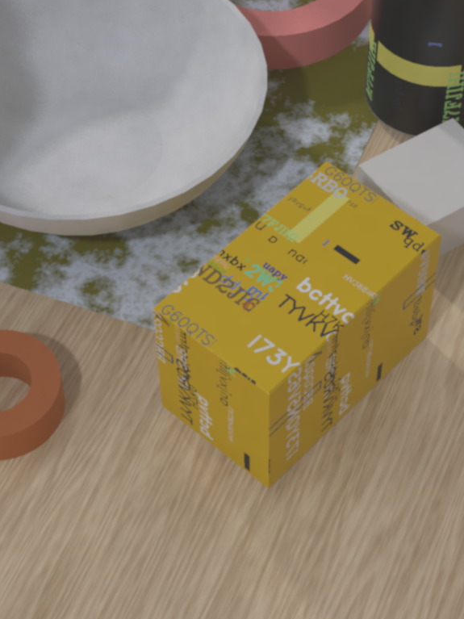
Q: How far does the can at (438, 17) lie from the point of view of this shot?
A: 70.4 cm
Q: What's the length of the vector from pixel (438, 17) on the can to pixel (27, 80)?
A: 22.1 cm
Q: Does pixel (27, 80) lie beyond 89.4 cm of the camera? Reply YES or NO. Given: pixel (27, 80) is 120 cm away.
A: YES
